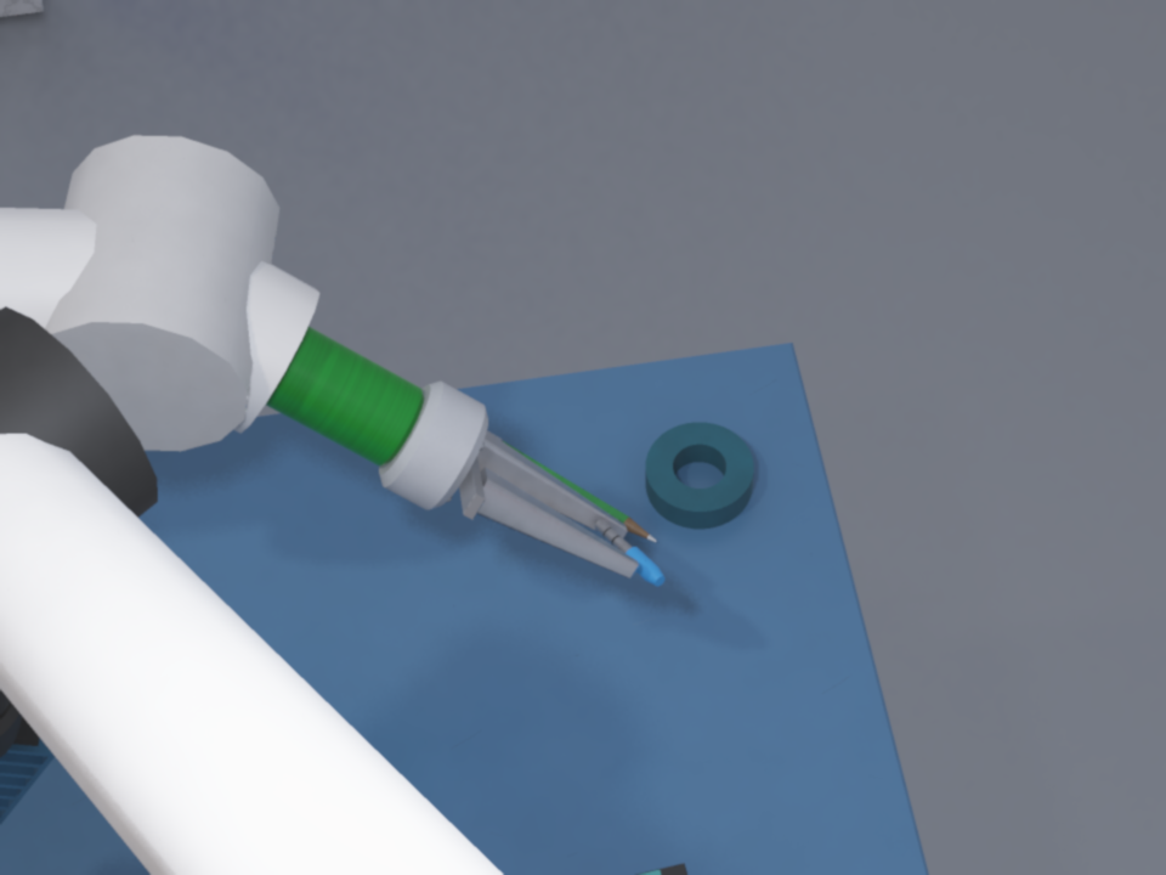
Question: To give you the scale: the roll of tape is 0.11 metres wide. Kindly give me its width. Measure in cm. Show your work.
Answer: True size = 11.0 cm (as stated)
Answer: 11.0 cm
